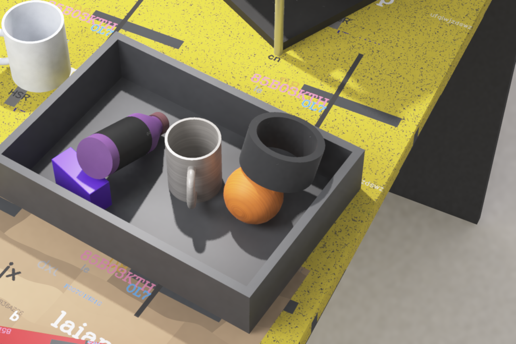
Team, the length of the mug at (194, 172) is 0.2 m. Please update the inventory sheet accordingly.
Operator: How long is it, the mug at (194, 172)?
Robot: 0.2 m.
